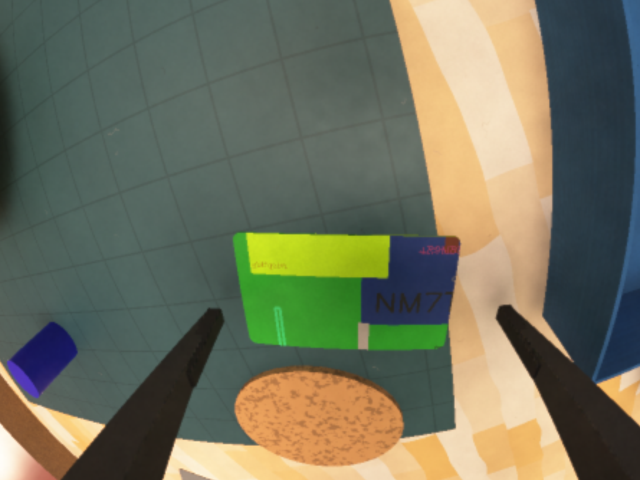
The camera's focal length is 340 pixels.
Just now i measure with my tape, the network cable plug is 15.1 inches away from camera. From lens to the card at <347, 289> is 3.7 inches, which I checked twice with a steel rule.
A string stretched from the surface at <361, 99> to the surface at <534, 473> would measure 8.2 inches.
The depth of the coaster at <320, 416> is 4.5 inches.
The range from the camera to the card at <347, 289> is 3.7 inches.
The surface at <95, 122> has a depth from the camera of 3.3 inches.
